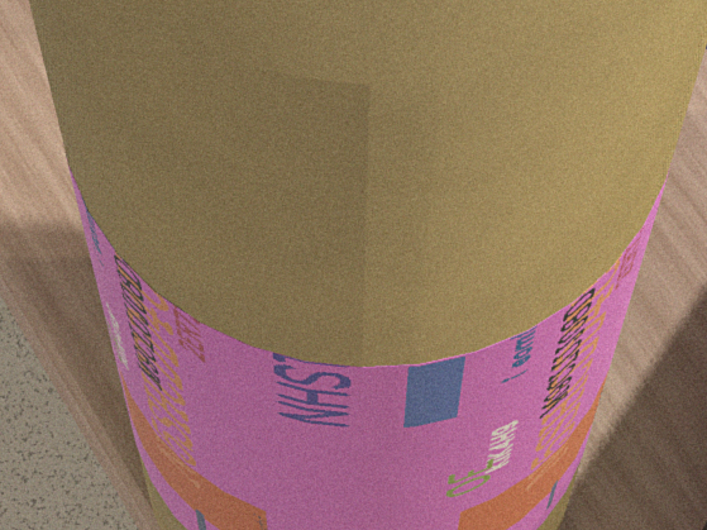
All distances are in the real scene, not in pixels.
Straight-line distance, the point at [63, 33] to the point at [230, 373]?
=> Roughly 73mm in a straight line.
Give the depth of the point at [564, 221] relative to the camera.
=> The depth is 270mm.
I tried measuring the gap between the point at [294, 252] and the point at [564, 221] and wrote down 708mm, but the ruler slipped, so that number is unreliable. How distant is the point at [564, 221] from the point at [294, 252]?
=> About 33mm, straight-line.
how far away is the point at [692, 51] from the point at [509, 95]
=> I'd say 37mm.
